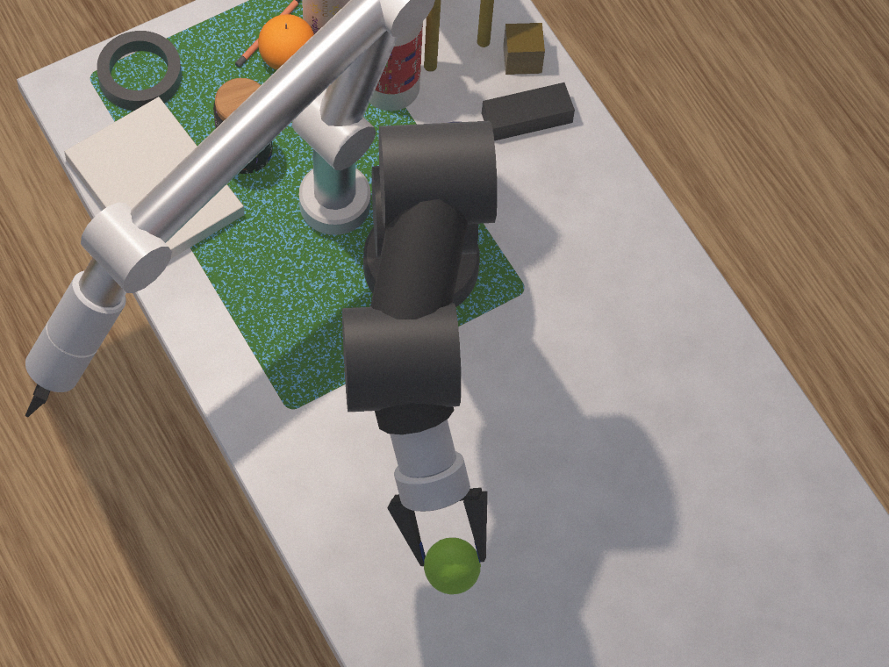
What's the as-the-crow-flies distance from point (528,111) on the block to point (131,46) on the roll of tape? 0.52 m.
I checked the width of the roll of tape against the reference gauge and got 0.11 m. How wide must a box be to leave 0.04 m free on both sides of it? 0.19 m.
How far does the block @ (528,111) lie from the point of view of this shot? 2.97 m.
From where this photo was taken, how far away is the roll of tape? 3.03 m.
